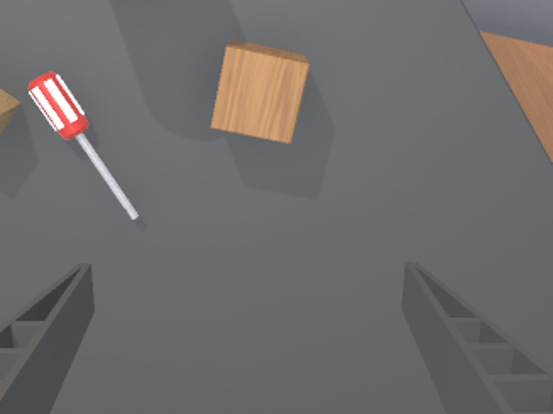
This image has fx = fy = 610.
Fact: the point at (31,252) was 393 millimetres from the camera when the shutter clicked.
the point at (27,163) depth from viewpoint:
372 millimetres.
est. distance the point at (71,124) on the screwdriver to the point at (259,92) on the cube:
113 millimetres.
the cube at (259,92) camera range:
317 millimetres.
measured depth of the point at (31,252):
393 millimetres.
